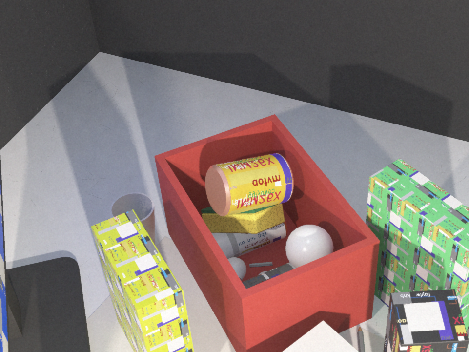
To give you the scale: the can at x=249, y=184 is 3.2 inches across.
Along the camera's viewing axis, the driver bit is 53.7 inches out.
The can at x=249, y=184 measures 3.2 inches across.
